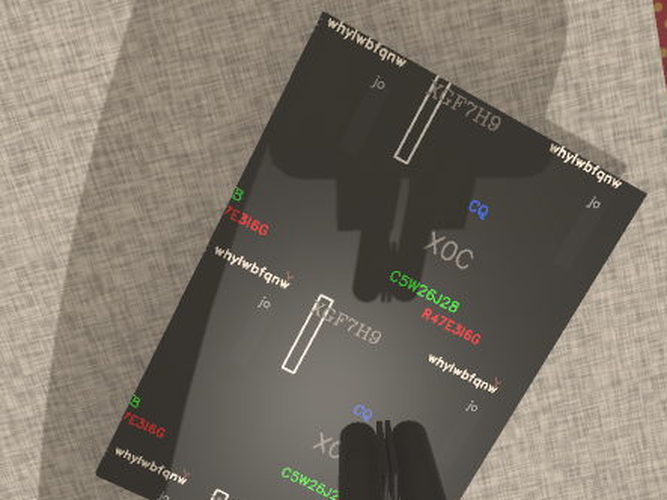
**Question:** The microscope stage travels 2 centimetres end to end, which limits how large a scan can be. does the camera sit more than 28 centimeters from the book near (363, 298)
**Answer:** no

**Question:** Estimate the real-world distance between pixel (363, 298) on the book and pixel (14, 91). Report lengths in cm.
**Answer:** 17.9 centimeters

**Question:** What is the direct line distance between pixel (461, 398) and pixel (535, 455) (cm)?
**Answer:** 6.5 centimeters

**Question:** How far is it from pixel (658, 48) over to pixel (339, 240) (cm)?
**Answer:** 16.6 centimeters

